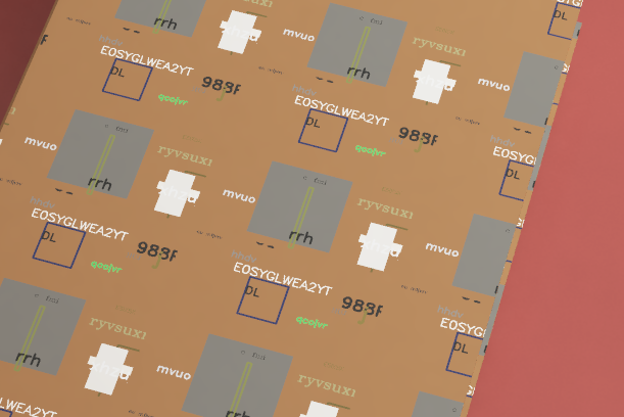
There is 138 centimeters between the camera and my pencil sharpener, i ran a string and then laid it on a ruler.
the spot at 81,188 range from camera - 59.7 centimeters
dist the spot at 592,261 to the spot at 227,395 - 11.4 centimeters
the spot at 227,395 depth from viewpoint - 56.7 centimeters
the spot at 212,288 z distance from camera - 58.3 centimeters
